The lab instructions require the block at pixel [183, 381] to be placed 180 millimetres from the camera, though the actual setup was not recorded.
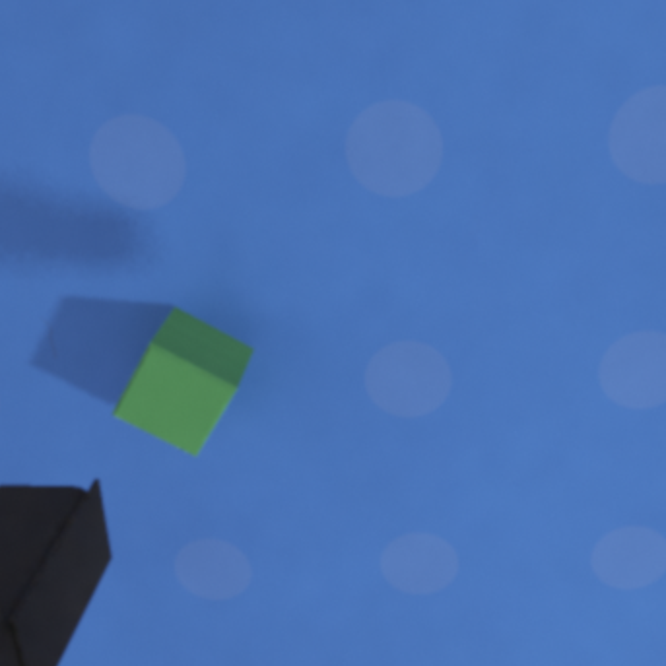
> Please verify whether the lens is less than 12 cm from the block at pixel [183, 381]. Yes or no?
no
